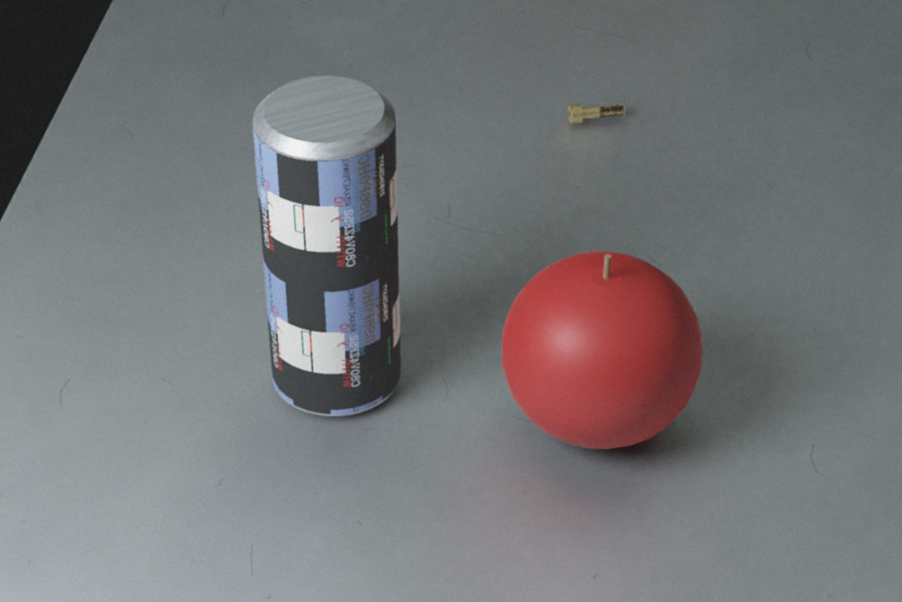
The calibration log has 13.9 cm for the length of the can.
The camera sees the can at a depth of 74.5 cm.
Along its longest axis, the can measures 13.9 cm.
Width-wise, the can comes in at 5.2 cm.
